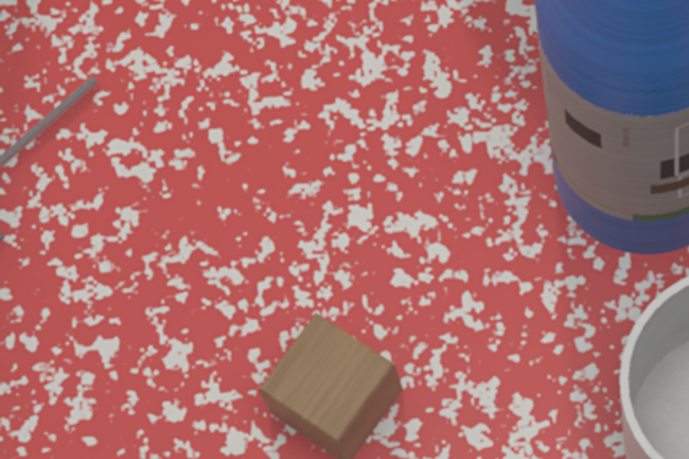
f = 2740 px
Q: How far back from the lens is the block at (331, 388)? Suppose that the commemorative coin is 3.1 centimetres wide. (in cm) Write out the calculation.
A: Actual size ≈ 4.7 cm
Opposite edges: (283, 356), (380, 421)
Size in pixels = √((380 - 283)² + (421 - 356)²) = 117 px
Distance = focal length × actual size / size in pixels = 2740 × 4.7 / 117 = 110.1 cm
